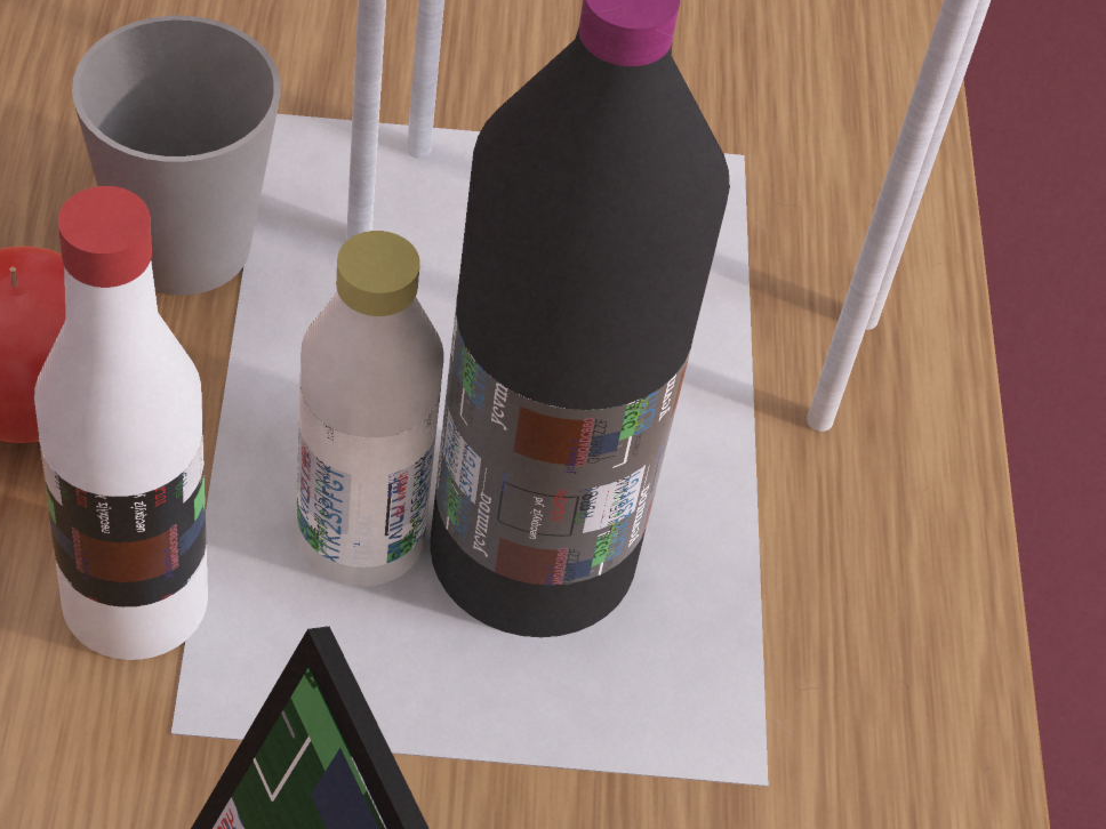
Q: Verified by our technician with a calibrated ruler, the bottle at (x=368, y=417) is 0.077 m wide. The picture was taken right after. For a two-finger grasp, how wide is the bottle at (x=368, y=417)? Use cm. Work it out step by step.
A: Real span = 7.7 cm (from the question)
No estimate is needed, so the answer is 7.7 cm.
